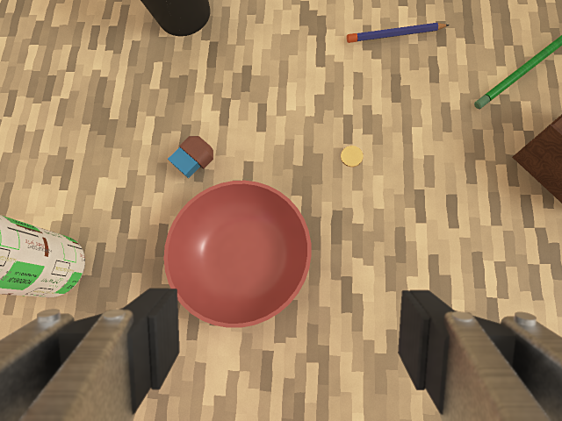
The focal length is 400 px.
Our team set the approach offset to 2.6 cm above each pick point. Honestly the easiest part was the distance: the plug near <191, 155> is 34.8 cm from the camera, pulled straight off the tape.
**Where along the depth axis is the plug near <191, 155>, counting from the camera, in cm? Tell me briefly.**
Based on your figure, 34.8 cm.

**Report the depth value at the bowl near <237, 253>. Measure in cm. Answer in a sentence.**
The depth is 33.6 cm.

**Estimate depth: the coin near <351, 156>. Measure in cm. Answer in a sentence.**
The depth is 35.1 cm.

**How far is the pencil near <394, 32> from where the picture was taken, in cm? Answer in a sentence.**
That's 37.5 cm.

